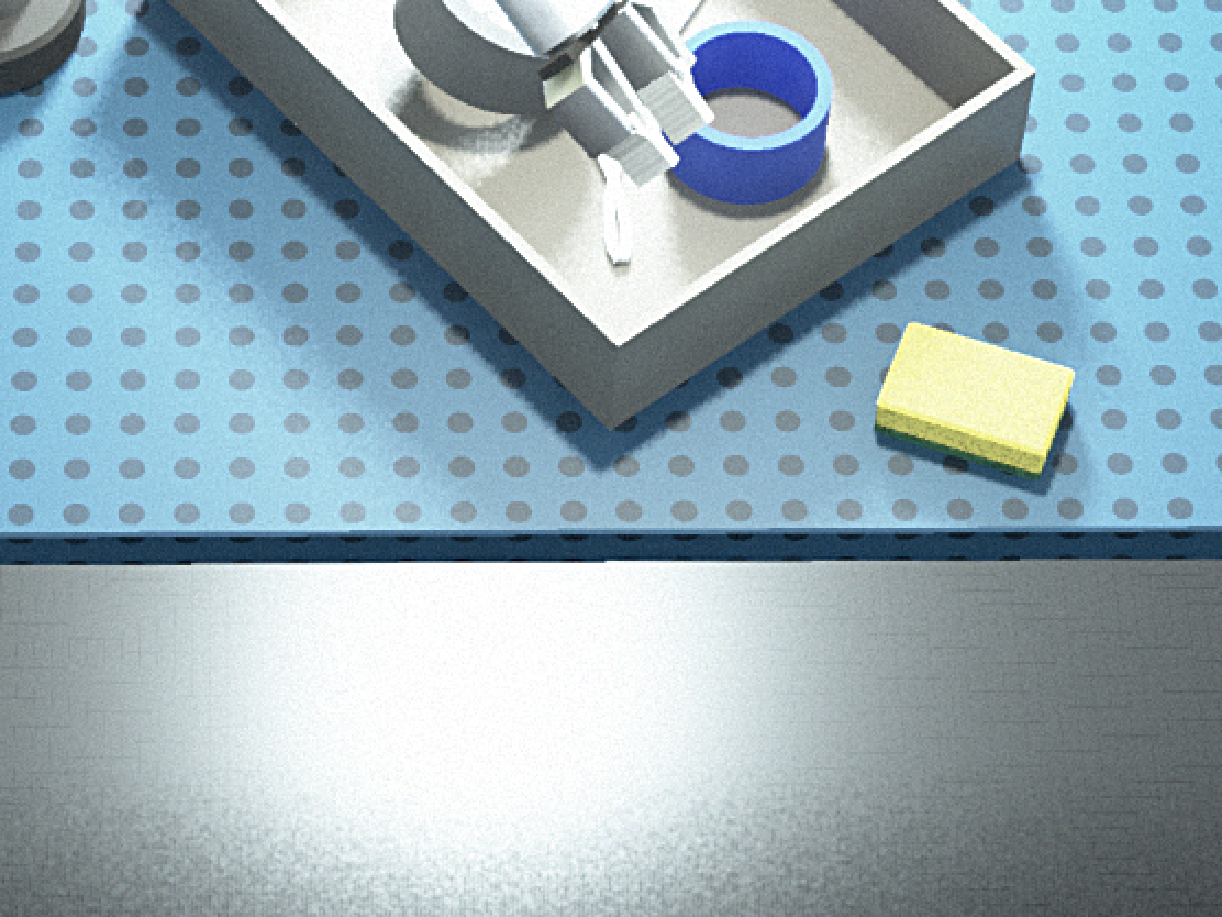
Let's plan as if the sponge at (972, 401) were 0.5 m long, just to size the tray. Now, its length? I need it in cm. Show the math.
Depth ≈ 276.4 cm
Opposite edges: (888, 375), (1059, 427)
Apparent size = √((1059 − 888)² + (427 − 375)²) = 179 px
Focal length ≈ 5220 px
Physical size = depth × apparent size / focal length = 276.4 × 179 / 5220 = 9.5 cm
